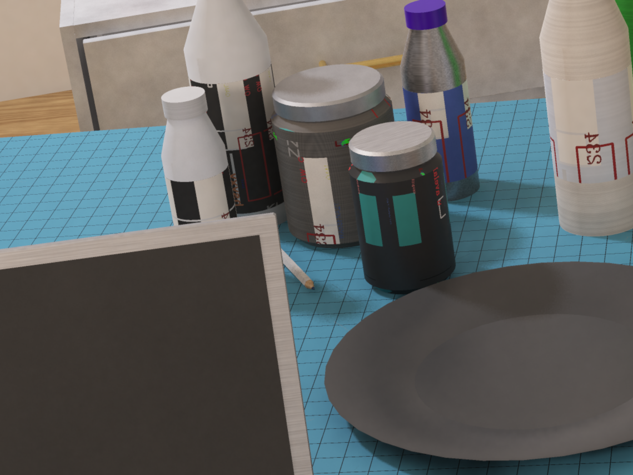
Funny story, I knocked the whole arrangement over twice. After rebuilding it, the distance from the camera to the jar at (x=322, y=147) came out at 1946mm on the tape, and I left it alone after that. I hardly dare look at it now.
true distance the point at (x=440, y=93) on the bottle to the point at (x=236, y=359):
687mm
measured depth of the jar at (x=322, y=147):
1946mm
